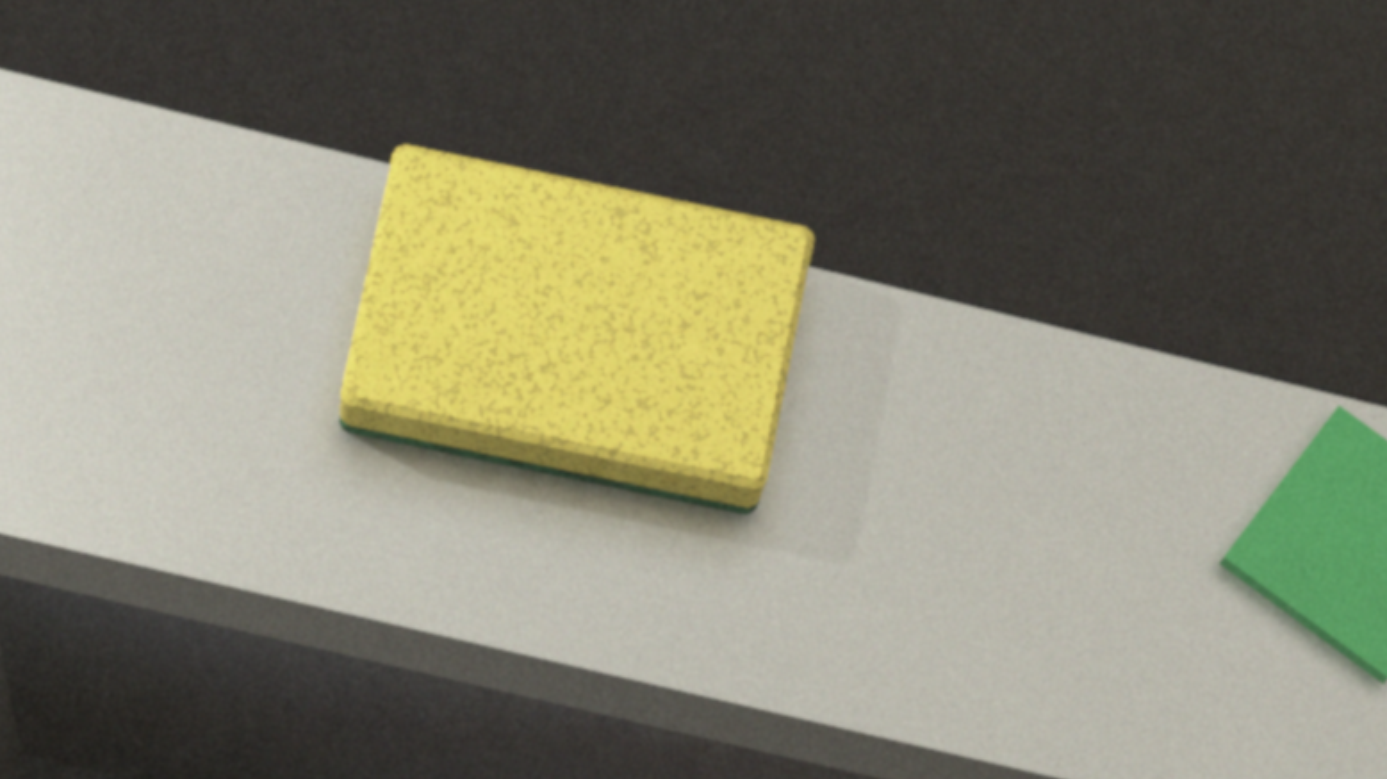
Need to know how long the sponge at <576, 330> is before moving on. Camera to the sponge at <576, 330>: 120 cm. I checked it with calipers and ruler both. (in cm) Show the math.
Distance ≈ 120.0 cm, as given
Edges: (364, 286), (786, 373)
Size in the image = √((786 − 364)² + (373 − 286)²) = 431 px
Focal length ≈ 4880 px
True size = distance × size in the image ÷ focal length = 120.0 × 431 ÷ 4880 = 10.6 cm
